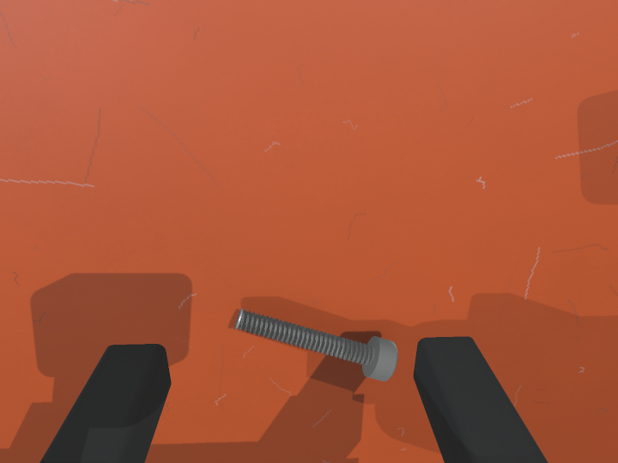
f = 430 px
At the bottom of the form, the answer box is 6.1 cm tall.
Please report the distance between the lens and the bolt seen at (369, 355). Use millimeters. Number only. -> 118
